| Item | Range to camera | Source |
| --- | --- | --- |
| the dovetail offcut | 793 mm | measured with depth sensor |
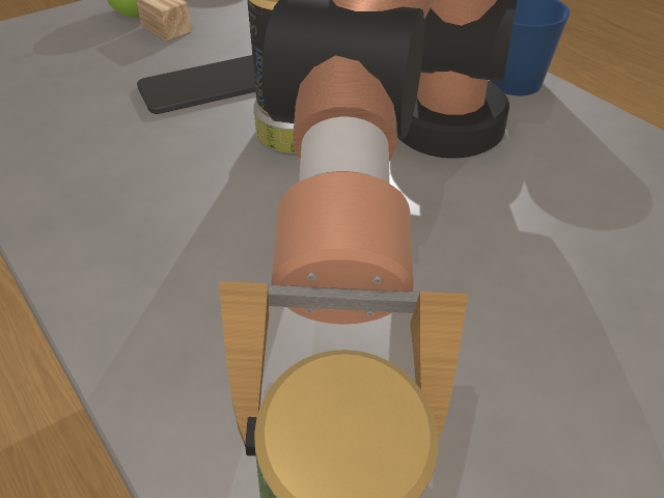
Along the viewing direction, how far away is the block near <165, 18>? 824 mm.
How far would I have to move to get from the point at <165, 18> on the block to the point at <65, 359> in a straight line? 487 mm.
